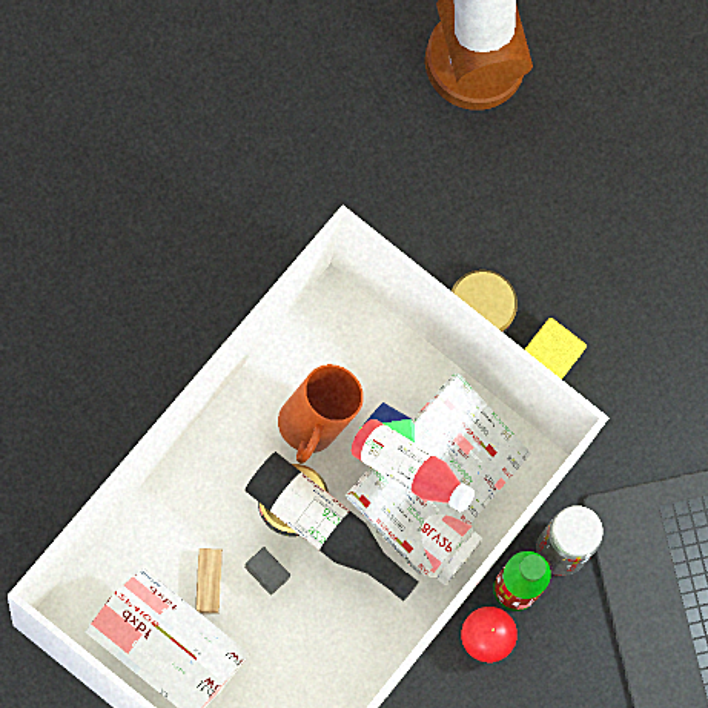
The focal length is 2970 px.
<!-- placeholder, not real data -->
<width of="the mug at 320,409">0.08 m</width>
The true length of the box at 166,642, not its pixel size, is 0.17 m.
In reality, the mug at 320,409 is 0.07 m wide.
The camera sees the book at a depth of 3.57 m.
